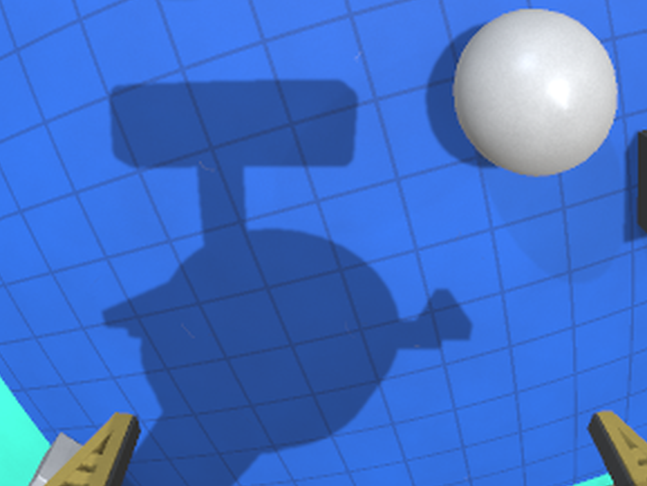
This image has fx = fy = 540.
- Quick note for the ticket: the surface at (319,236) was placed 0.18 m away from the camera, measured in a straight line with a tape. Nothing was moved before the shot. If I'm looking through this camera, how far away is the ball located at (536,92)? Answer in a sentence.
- The z-distance from the camera to the ball located at (536,92) is 0.113 m.
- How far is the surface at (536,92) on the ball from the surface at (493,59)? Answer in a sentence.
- The surface at (536,92) on the ball and the surface at (493,59) are 0.013 m apart.
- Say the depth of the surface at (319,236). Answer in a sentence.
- In camera coordinates, the surface at (319,236) has a depth of 0.18 m.
